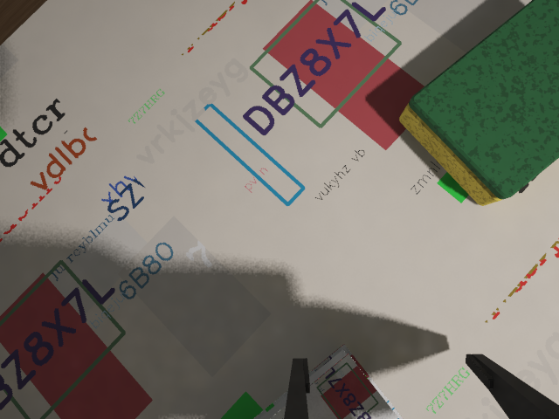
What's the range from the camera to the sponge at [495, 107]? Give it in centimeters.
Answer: It's 15.5cm away.
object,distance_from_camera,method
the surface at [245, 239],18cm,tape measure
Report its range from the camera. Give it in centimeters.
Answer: Depth: 18cm.
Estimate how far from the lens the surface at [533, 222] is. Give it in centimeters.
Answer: The camera is 16.8cm from the surface at [533, 222].
